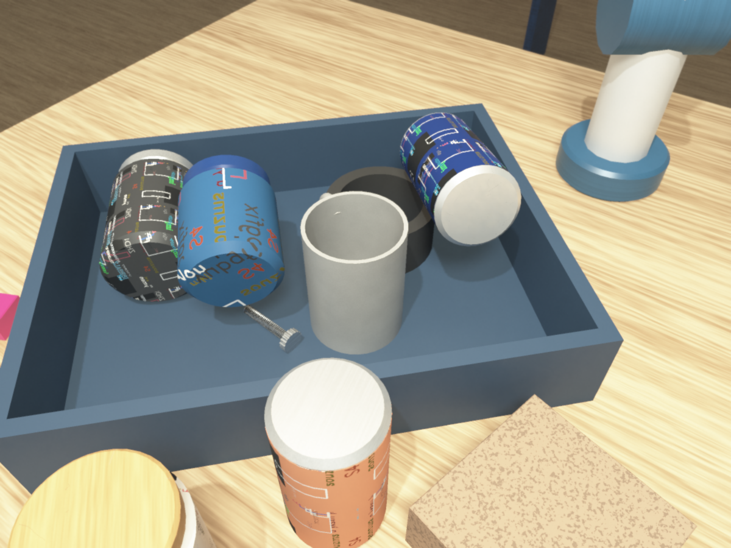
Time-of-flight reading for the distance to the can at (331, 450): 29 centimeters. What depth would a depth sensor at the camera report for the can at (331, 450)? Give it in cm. 29 centimeters.
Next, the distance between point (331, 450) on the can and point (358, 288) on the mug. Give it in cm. Roughly 15 centimeters.
